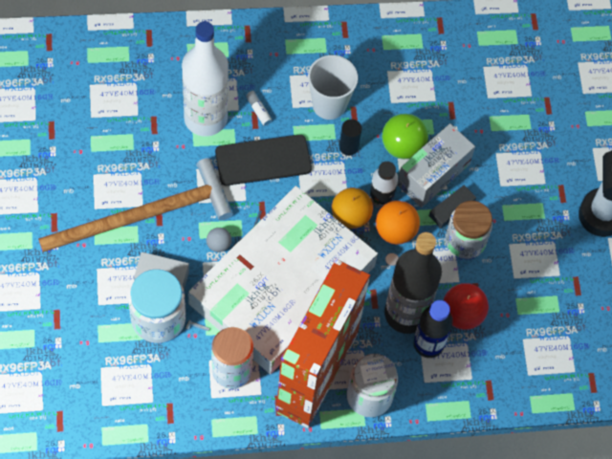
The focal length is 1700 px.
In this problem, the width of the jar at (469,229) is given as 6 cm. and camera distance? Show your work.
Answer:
Physical span = 6.0 cm (given)
Endpoints: (450, 223), (489, 236)
Span in pixels = sqrt((489 - 450)**2 + (236 - 223)**2) = 41 px
Distance from the camera = focal length * physical span / span in pixels = 1700 * 6.0 / 41 = 248.8 cm
